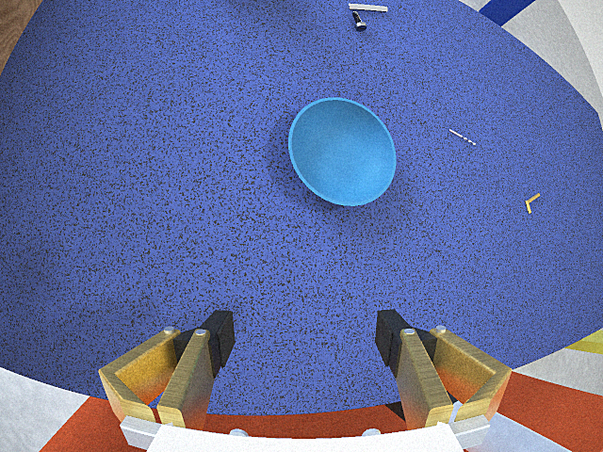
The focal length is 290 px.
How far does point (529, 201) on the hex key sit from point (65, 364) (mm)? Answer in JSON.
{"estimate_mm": 638}

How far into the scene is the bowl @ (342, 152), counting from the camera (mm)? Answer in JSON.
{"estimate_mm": 289}

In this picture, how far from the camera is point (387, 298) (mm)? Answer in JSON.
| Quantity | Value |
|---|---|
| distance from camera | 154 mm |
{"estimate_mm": 154}

